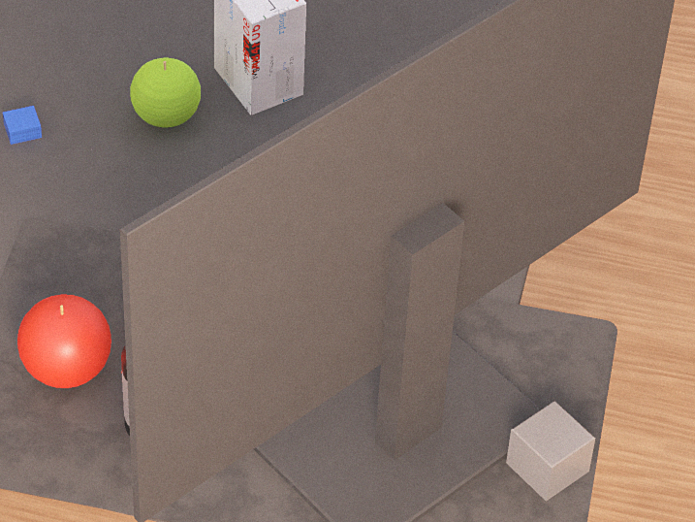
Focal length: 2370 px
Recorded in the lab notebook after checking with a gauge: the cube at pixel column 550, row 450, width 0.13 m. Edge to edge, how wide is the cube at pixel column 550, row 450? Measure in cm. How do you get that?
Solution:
Real size: about 13.0 cm (as stated)
Answer: 13.0 cm
